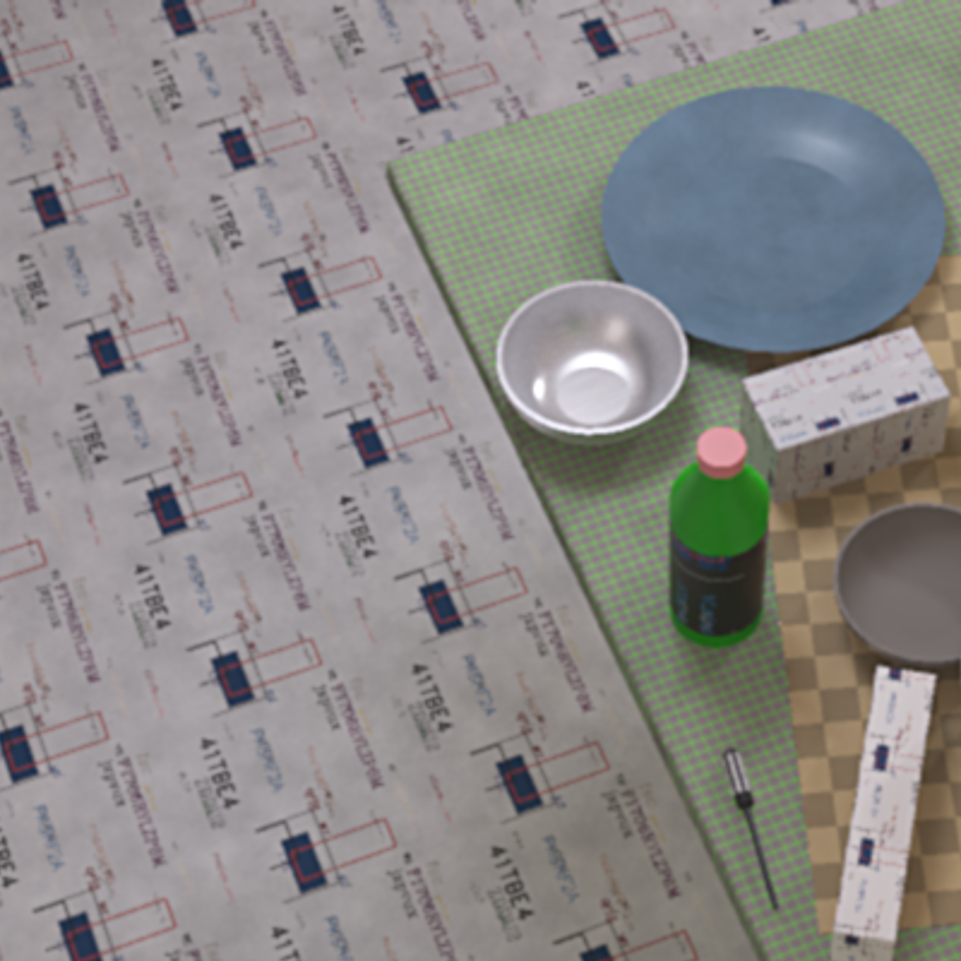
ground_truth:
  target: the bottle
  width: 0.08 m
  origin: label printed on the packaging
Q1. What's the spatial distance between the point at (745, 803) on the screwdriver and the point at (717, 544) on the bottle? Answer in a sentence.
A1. A string stretched from the point at (745, 803) on the screwdriver to the point at (717, 544) on the bottle would measure 0.22 m.

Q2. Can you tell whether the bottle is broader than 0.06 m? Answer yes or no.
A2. Yes

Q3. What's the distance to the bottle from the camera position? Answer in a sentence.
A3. The camera sees the bottle at a depth of 2.29 m.

